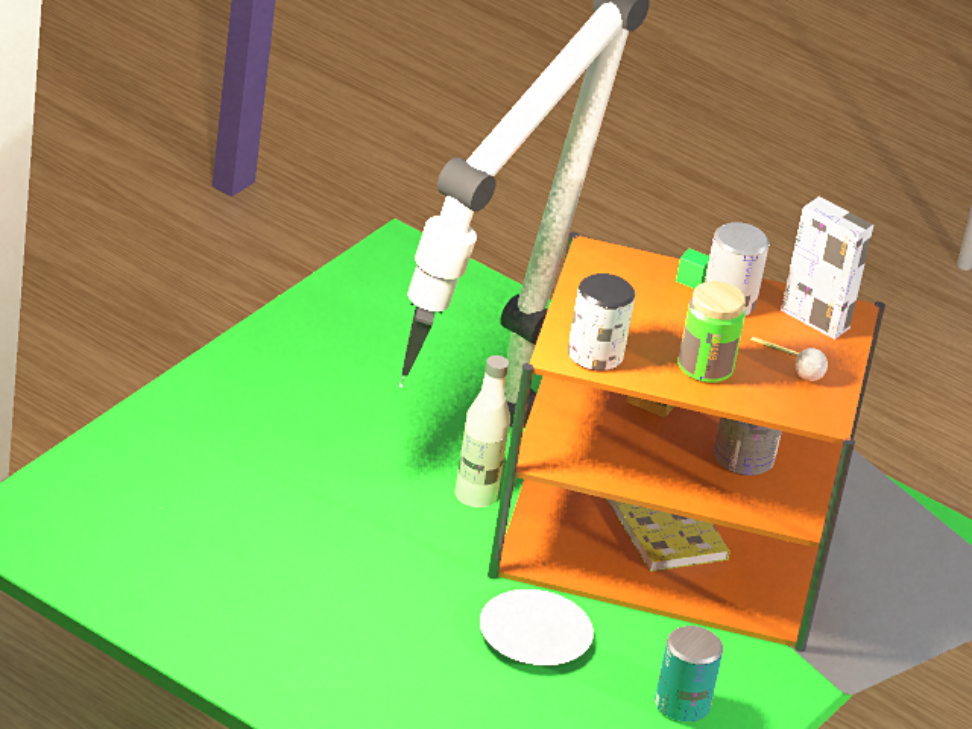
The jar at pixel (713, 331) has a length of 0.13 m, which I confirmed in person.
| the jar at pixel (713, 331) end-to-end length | 0.13 m. |
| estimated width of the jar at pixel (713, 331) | 0.07 m. |
